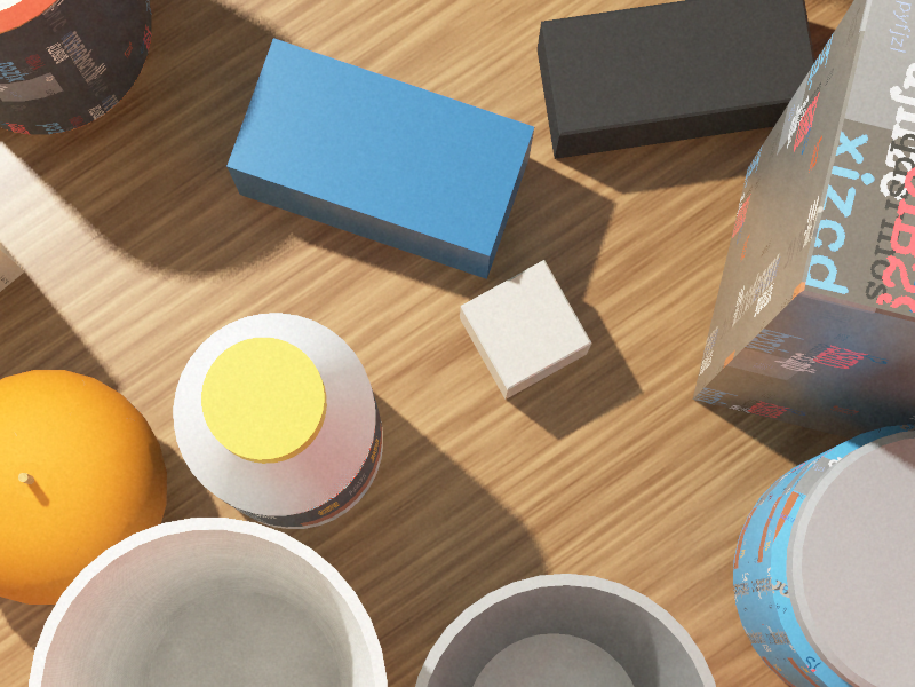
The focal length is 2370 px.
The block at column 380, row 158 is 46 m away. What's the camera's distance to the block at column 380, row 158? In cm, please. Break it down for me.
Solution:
46 m can't be right, so I'll go by the picture.
True size ≈ 7.9 cm
Opposite edges: (246, 112), (512, 203)
Size in pixels = √((512 − 246)² + (203 − 112)²) = 281 px
Distance from the camera = focal length × true size ÷ size in pixels = 2370 × 7.9 ÷ 281 = 66.6 cm
